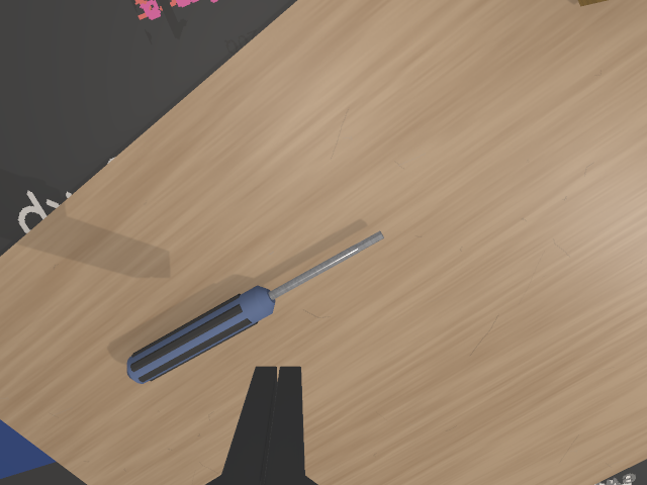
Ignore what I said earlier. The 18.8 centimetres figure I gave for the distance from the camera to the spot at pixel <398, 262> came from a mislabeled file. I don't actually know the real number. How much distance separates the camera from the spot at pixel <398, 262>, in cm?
16.7
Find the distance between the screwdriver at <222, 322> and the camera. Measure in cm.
16.1
